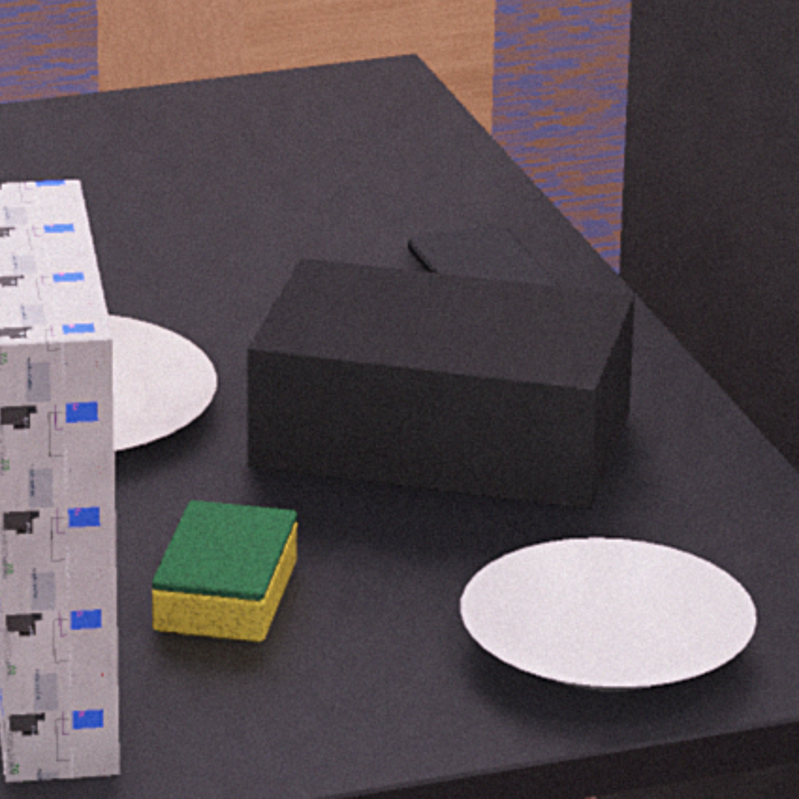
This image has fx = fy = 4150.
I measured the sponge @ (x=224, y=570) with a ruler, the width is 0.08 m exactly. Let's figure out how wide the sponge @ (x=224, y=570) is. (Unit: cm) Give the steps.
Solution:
Real size ≈ 8.0 cm (from the question)
No estimate is needed, so the answer is 8.0 cm.
